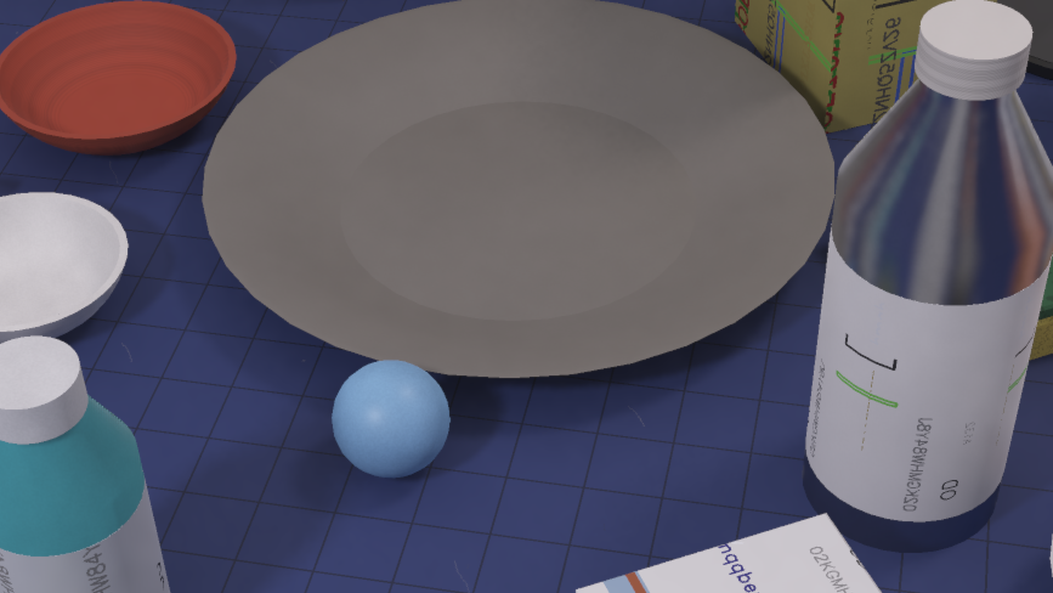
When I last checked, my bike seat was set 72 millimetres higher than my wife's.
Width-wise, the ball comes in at 39 millimetres.
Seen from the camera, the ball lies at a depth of 631 millimetres.
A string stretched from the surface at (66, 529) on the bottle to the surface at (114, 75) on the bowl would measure 350 millimetres.
